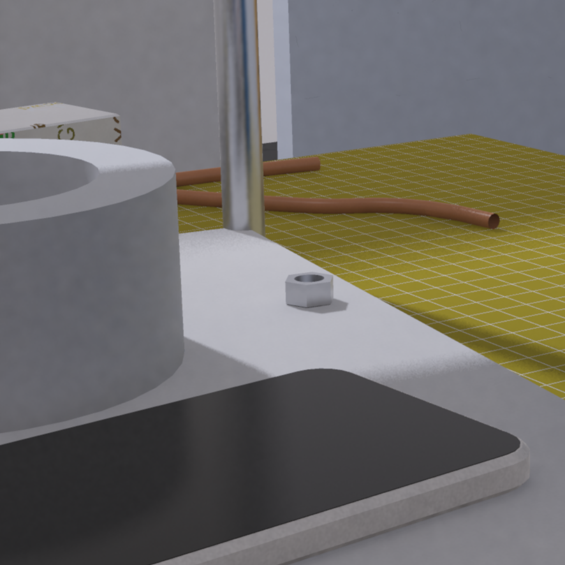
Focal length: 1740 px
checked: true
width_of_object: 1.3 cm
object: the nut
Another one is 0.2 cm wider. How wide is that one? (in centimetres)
Going by the figure you gave, it's 1.5 cm.

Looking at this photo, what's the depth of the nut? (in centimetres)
47.8 cm.

